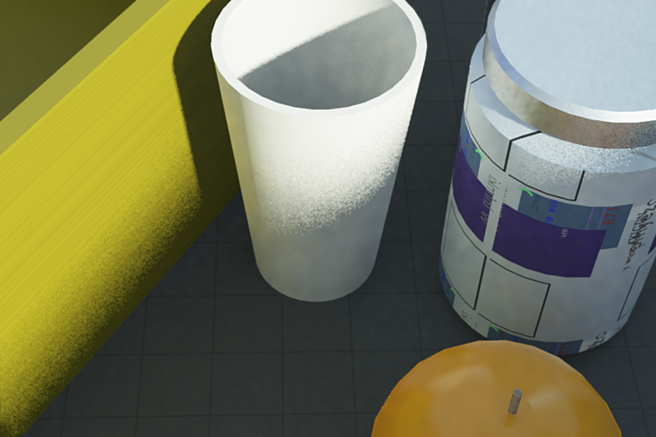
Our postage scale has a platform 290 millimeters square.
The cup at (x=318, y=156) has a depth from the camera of 343 millimeters.
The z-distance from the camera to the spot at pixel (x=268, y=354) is 405 millimeters.
